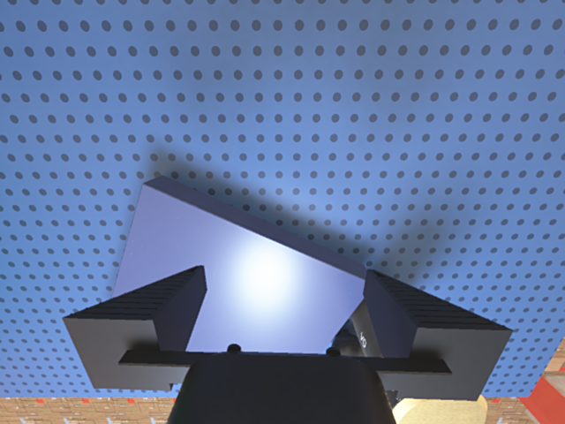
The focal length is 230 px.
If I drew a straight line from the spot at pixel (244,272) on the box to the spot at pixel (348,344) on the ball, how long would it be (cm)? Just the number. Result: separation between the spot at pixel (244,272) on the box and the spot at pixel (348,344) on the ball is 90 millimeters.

9

